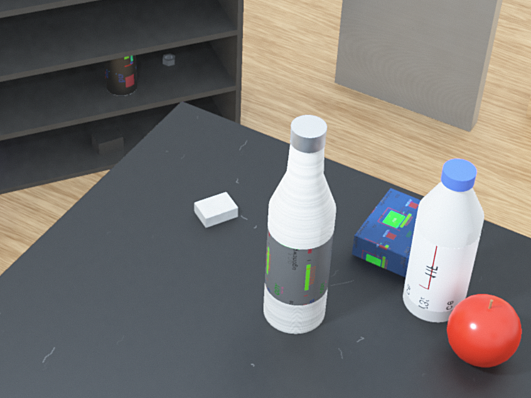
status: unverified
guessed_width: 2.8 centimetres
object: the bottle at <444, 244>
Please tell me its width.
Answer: 5.9 centimetres
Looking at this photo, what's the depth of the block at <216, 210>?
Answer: 117.7 centimetres
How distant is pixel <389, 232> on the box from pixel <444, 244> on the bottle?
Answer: 12.5 centimetres
